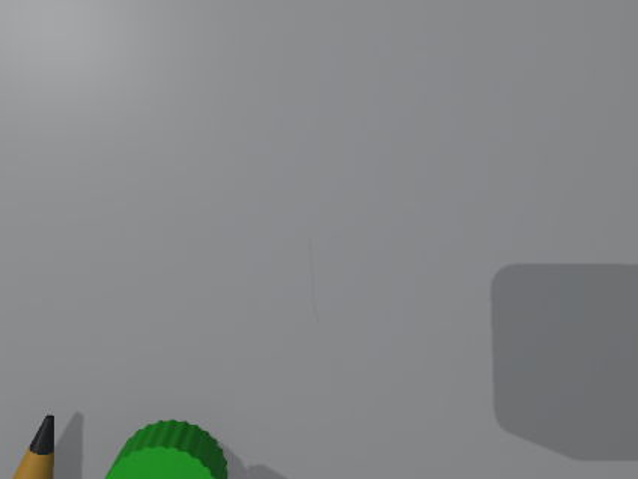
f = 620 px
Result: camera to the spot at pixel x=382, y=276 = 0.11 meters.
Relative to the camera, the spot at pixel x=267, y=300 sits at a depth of 0.11 meters.
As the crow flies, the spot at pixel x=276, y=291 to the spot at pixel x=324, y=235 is 0.013 meters.
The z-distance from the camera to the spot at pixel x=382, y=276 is 0.11 meters.
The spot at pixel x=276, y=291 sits 0.11 meters from the camera.
